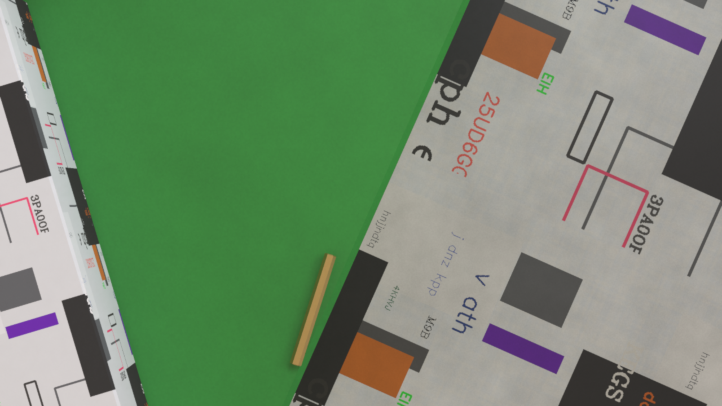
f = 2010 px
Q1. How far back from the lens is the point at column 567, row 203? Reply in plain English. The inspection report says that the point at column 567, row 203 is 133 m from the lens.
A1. I think there's been a mix-up: it looks like 133 cm, not 133 m.

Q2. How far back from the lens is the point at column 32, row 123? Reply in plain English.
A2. The camera is 55.4 cm from the point at column 32, row 123.

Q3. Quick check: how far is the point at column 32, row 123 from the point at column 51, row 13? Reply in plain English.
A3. Straight line: 6.7 cm.

